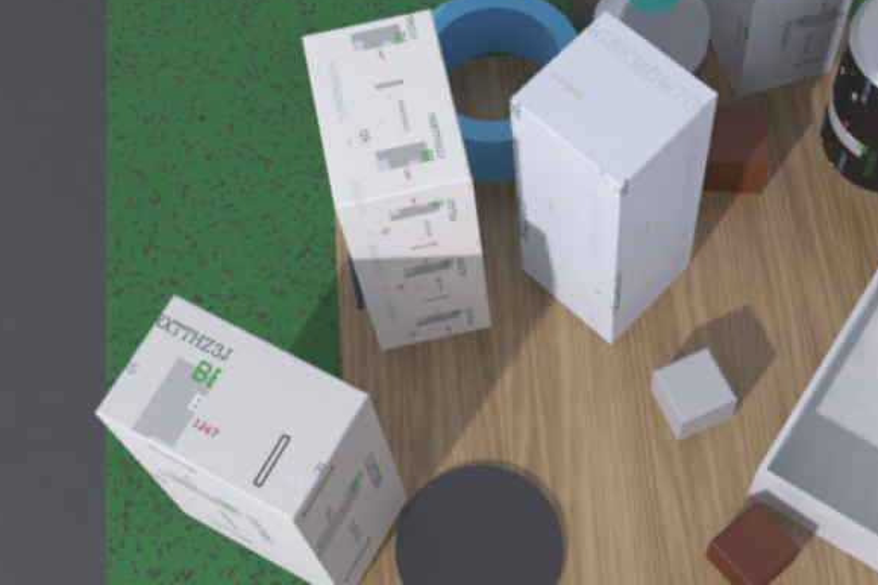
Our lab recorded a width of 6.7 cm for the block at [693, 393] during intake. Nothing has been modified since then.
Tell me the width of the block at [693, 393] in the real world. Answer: 6.7 cm
